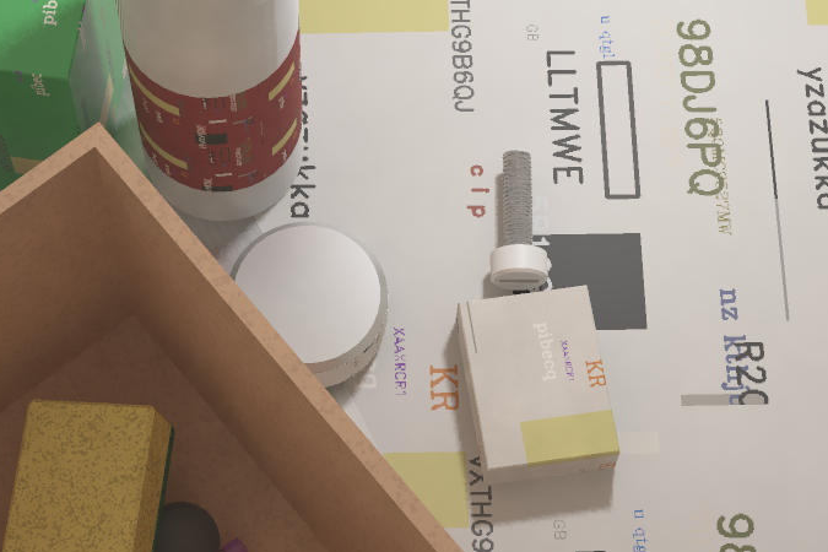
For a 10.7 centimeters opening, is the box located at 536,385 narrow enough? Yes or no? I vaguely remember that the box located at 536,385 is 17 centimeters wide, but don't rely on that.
Yes.
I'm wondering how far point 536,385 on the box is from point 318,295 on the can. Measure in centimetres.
About 12.3 centimeters.
